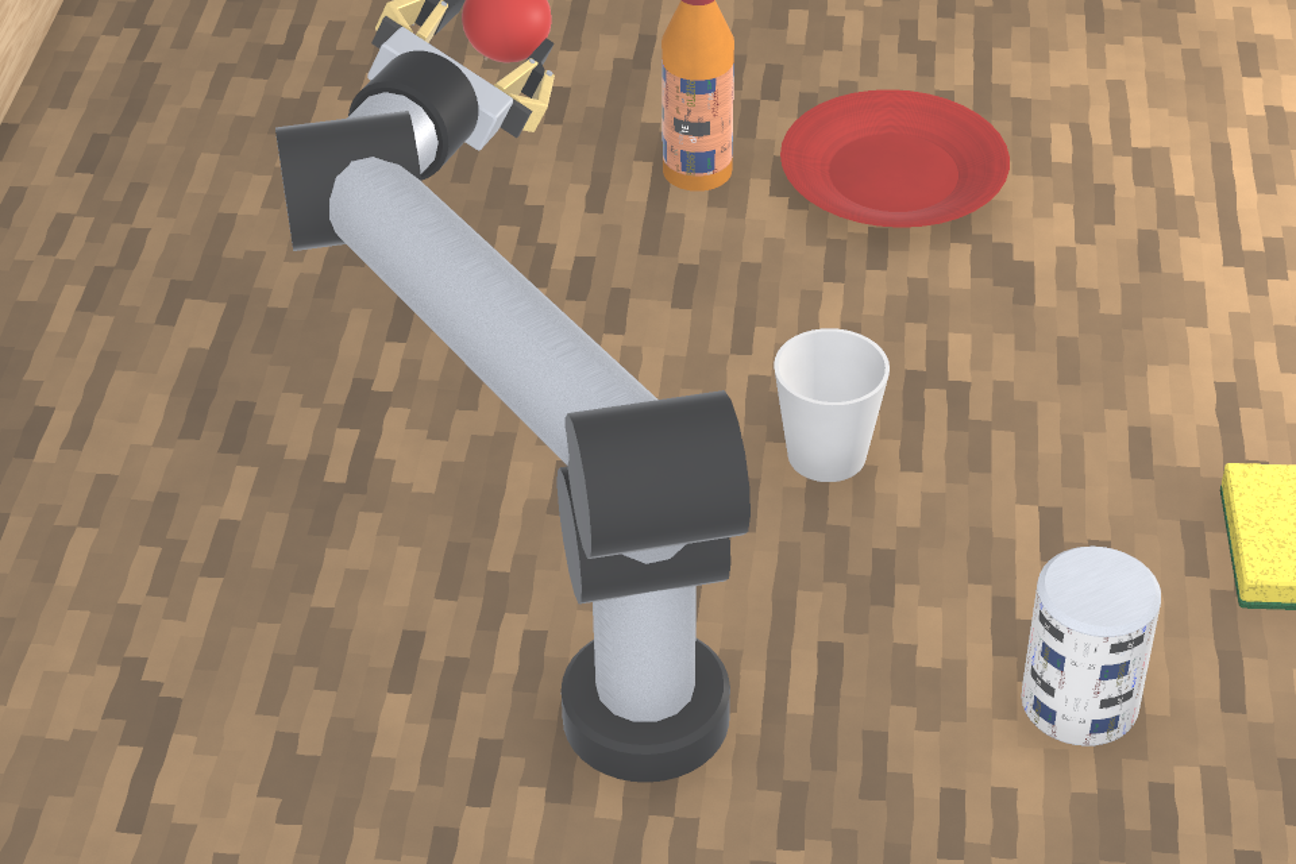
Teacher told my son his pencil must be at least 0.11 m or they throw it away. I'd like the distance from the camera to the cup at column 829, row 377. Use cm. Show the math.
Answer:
True size ≈ 10.5 cm
Edges: (825, 328), (848, 477)
Size in the image = √((848 − 825)² + (477 − 328)²) = 151 px
Focal length ≈ 2390 px
Depth = focal length × true size ÷ size in the image = 2390 × 10.5 ÷ 151 = 166.2 cm
